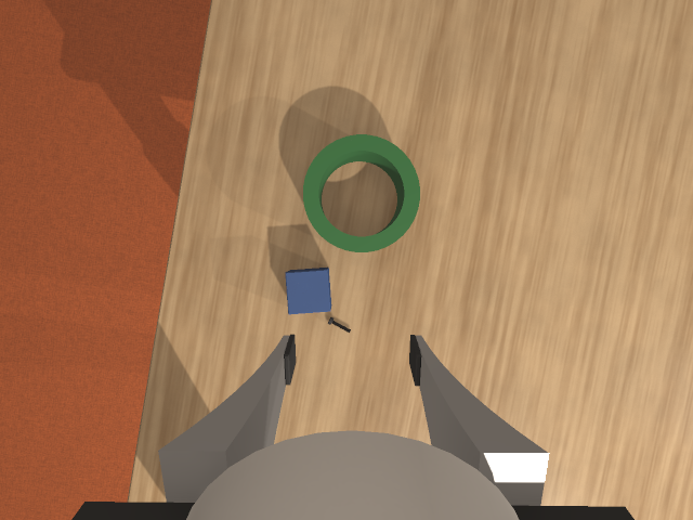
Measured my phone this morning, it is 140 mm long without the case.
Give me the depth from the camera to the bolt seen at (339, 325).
about 418 mm
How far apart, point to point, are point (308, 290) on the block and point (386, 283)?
about 85 mm
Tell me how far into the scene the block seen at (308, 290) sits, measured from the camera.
about 383 mm
